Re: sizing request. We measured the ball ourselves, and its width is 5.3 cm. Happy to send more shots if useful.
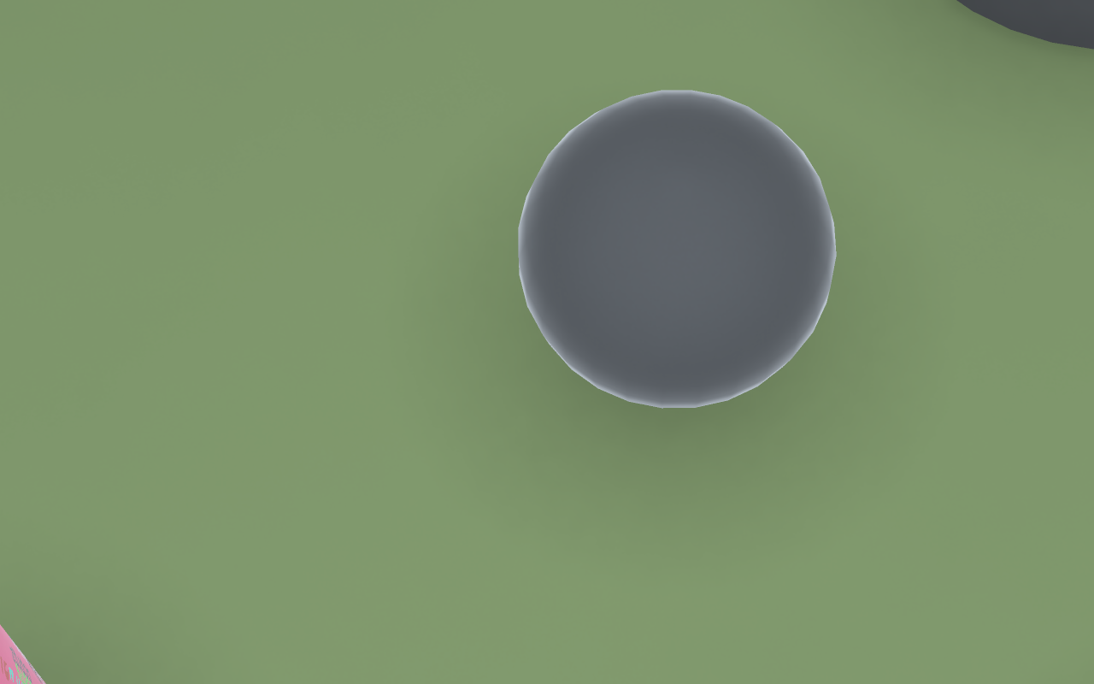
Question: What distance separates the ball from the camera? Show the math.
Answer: Actual size: about 5.3 cm (from the question)
Endpoints: (519, 248), (835, 248)
Size in pixels = 835 - 519 = 316 px
Focal length: about 2220 px
Distance from the camera = focal length * actual size / size in pixels = 2220 * 5.3 / 316 = 37.2 cm
